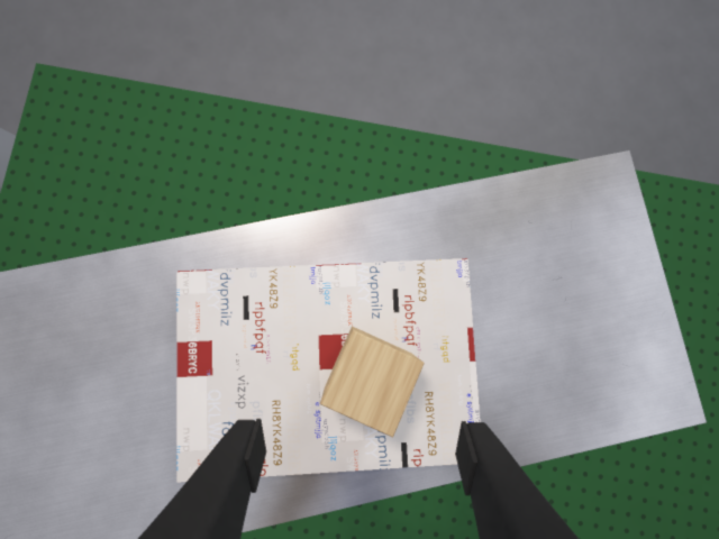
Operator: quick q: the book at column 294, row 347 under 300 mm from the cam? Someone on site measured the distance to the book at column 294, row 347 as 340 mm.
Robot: No
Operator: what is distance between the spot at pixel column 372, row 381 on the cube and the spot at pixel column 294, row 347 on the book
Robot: A straight line from the spot at pixel column 372, row 381 on the cube to the spot at pixel column 294, row 347 on the book would be 93 mm long.
